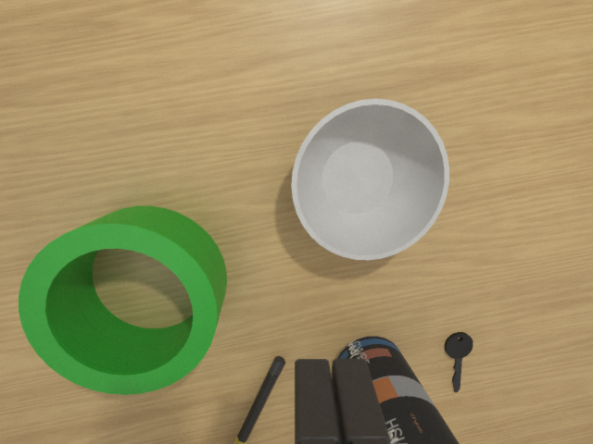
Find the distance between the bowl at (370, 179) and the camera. I'd say 21.6 cm.
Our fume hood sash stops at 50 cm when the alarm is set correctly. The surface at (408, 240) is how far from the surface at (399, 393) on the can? Somewhere around 8.9 cm.
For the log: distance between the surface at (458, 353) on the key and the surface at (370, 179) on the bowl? Approximately 15.9 cm.
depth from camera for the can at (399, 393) Its depth is about 18.8 cm.
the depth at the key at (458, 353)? That's 25.7 cm.
